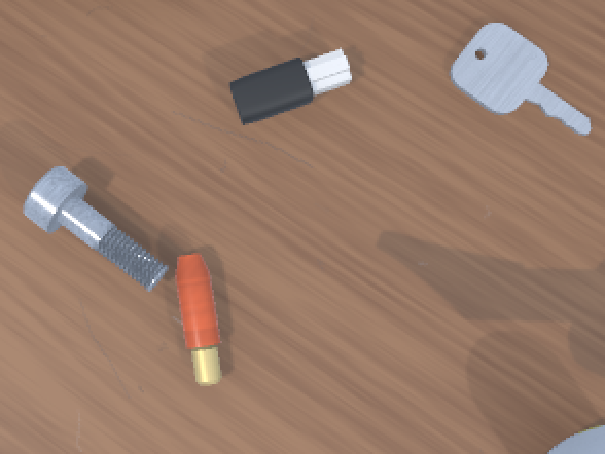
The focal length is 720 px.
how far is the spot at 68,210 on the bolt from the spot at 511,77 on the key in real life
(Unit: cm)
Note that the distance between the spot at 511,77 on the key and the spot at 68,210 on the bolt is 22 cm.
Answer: It's 22 cm, as stated.
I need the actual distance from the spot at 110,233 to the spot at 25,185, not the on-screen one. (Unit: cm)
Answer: 5.9 cm
